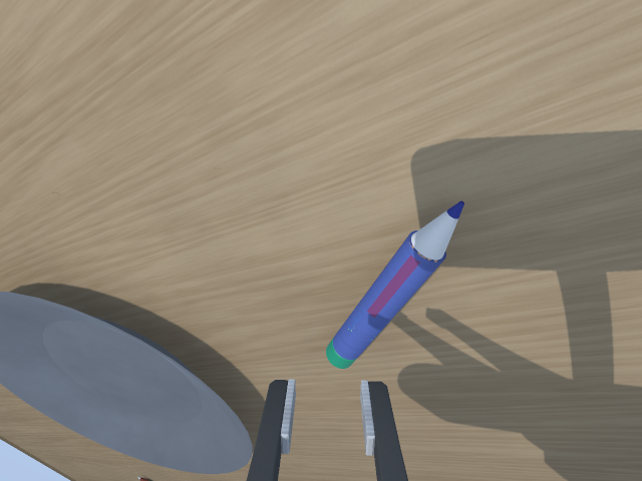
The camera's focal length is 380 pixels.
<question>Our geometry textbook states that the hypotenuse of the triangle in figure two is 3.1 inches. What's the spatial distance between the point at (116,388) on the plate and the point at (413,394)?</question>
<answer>About 9.8 inches apart.</answer>
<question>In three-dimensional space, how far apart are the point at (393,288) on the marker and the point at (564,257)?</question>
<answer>approx 2.5 inches</answer>
